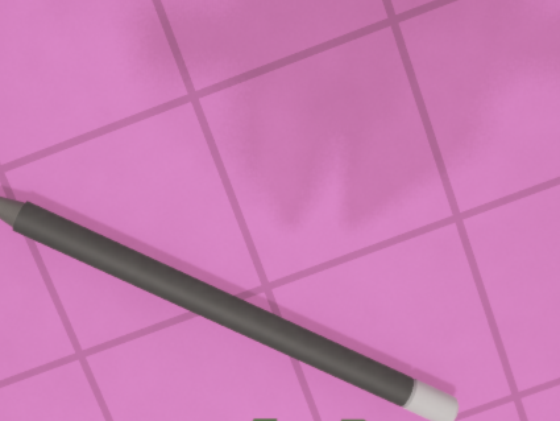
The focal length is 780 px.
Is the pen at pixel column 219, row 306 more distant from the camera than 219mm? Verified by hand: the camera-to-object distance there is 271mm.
Yes.

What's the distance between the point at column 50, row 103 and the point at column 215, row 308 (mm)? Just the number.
91

